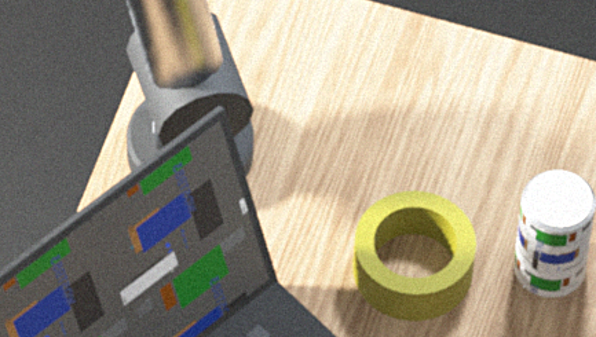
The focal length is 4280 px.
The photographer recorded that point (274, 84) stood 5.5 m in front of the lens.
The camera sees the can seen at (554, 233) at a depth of 5.2 m.
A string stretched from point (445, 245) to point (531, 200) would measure 0.19 m.
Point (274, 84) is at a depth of 5.5 m.
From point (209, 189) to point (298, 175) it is 0.28 m.
